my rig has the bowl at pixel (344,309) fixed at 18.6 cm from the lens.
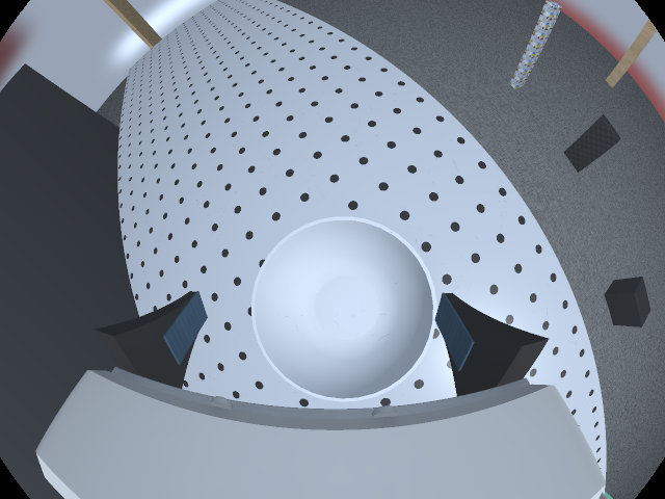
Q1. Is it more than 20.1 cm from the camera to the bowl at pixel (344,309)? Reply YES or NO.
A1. NO

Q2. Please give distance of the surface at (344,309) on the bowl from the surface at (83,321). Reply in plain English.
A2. 46.4 cm

